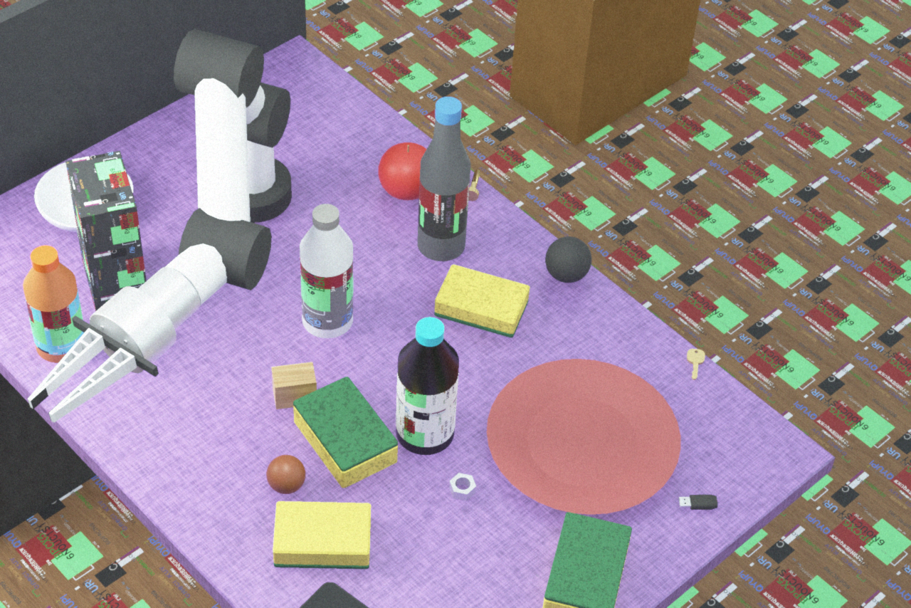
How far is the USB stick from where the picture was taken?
1.96 m
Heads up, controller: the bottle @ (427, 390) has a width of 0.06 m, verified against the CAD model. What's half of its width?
0.03 m
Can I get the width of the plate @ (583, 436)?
0.2 m
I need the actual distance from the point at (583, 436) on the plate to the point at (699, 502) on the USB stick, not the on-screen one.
0.14 m
